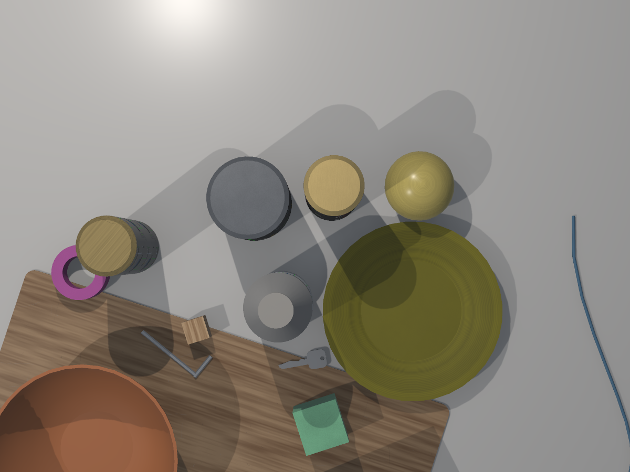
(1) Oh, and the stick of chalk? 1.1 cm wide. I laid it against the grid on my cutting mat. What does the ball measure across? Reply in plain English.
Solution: Close to 6.5 cm.
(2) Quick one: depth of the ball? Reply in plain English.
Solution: The depth is 95 cm.
